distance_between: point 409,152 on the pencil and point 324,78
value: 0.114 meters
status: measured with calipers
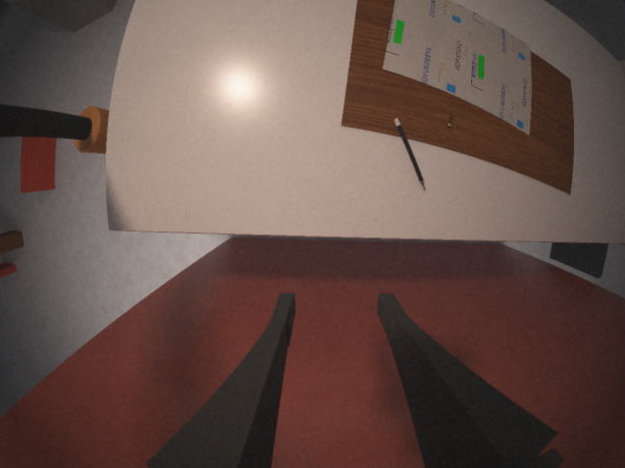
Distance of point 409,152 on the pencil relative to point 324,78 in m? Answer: 0.114 meters.
